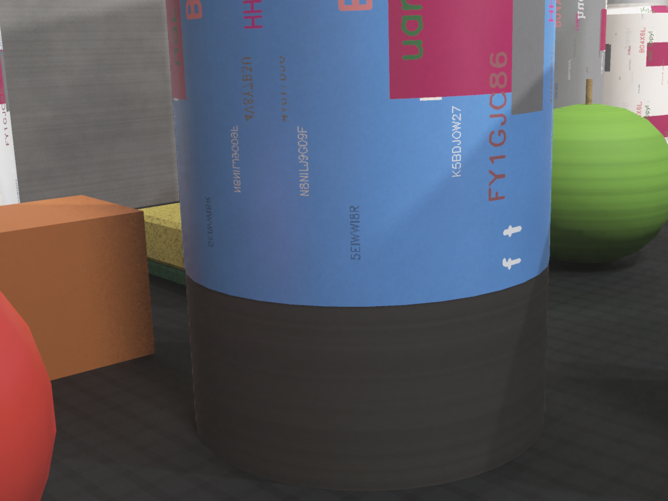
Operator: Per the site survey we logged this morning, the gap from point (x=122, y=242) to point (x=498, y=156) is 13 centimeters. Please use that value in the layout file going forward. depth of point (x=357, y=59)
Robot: 16.6 centimeters
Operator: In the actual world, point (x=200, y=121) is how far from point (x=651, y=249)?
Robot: 27.1 centimeters
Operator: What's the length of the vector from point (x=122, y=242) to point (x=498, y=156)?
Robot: 13 centimeters
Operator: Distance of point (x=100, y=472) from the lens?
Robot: 19.8 centimeters
